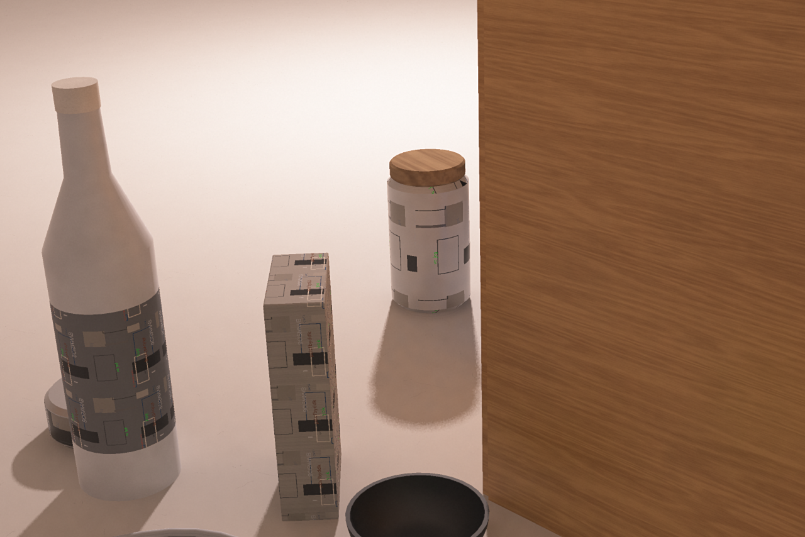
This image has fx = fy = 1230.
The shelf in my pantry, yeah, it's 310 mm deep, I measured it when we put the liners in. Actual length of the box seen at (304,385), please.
186 mm
